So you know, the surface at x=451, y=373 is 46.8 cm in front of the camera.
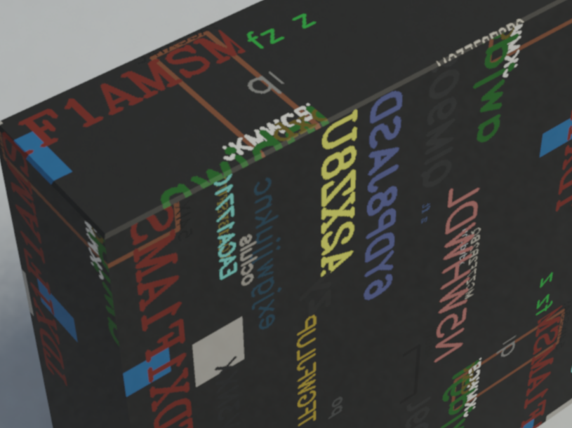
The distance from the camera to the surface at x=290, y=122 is 35.4 cm.
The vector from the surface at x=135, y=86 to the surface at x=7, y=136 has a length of 3.3 cm.
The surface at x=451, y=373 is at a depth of 46.8 cm.
